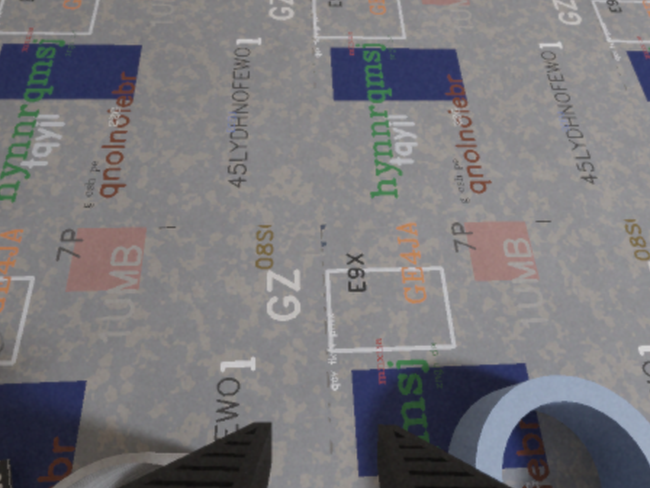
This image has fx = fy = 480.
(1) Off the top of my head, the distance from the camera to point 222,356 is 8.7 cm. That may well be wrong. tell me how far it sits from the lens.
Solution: ~29.4 cm
